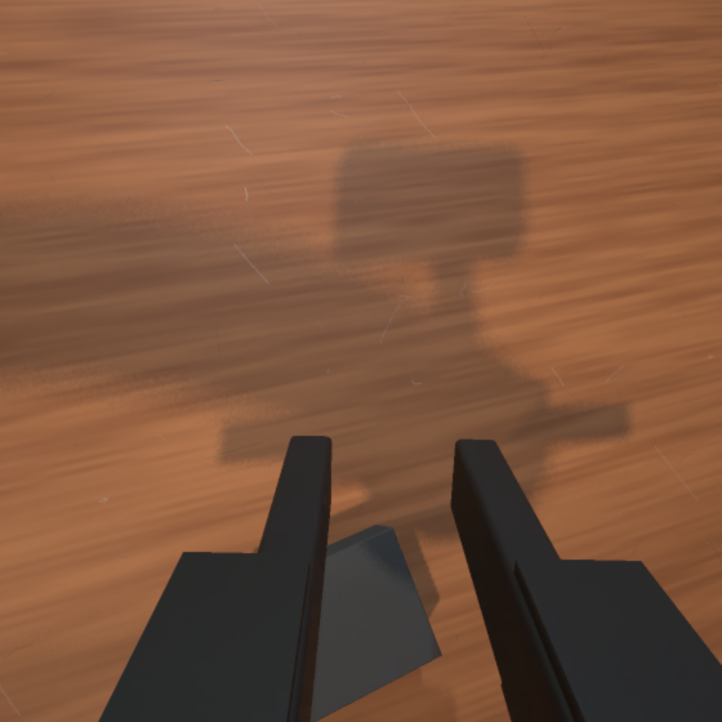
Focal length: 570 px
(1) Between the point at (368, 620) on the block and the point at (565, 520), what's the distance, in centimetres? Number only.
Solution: 8.5
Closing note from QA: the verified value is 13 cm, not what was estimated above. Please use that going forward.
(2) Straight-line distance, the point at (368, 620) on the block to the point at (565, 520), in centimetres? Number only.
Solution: 13
